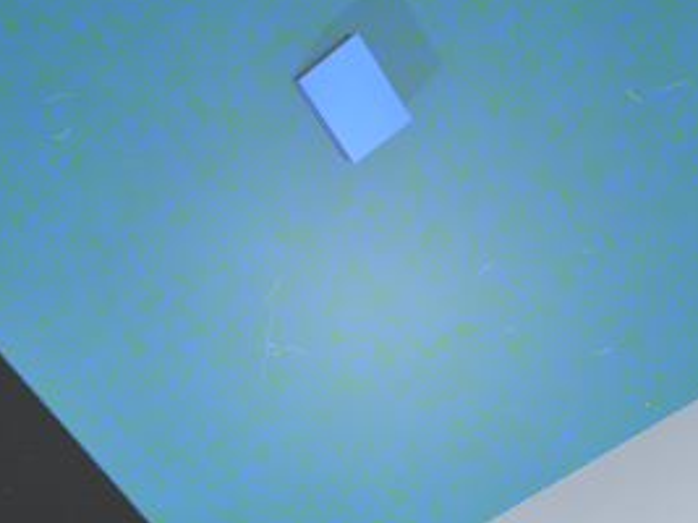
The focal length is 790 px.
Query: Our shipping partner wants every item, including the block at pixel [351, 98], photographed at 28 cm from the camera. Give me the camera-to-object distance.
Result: 36.1 cm
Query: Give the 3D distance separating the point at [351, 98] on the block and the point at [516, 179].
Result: 9.6 cm
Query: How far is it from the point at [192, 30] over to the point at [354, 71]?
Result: 7.2 cm
